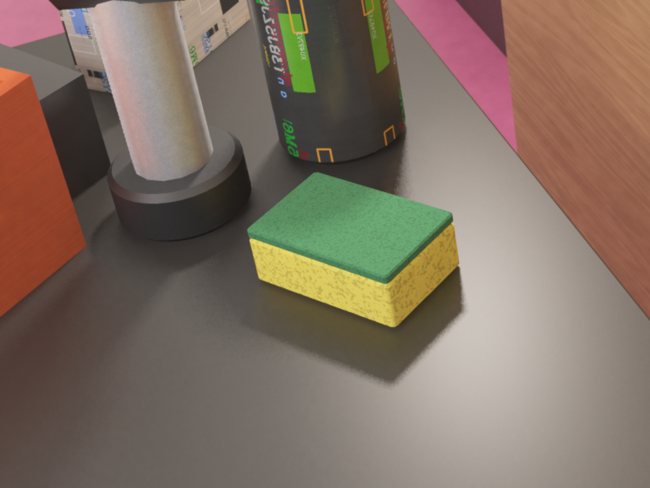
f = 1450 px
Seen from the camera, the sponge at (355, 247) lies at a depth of 77.1 centimetres.
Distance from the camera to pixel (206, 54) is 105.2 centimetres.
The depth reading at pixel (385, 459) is 69.2 centimetres.
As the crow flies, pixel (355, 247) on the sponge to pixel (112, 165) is 19.1 centimetres.
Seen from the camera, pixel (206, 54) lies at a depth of 105.2 centimetres.
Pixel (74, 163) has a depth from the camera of 92.1 centimetres.
